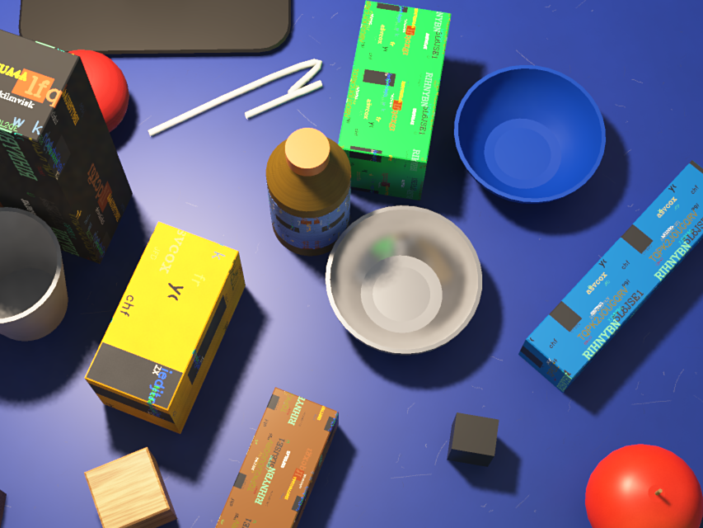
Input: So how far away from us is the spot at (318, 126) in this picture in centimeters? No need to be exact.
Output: 99 centimeters.
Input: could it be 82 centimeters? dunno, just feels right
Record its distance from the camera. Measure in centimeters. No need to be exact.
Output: 99 centimeters.
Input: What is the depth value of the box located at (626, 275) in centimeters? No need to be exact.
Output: 91 centimeters.
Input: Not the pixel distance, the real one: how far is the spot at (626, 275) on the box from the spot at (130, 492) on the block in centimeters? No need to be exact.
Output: 38 centimeters.
